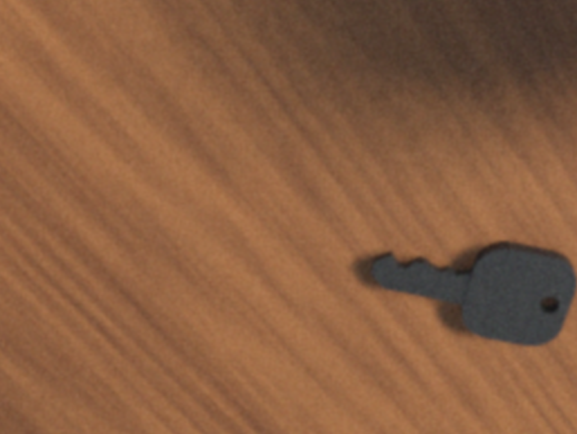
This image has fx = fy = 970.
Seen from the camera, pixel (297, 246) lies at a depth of 0.19 metres.
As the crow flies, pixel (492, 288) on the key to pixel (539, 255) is 0.01 metres.
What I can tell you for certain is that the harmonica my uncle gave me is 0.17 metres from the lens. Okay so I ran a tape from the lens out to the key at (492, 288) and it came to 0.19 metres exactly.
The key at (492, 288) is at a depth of 0.19 metres.
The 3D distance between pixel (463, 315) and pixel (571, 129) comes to 0.04 metres.
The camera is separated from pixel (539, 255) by 0.19 metres.
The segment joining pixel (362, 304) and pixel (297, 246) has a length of 0.02 metres.
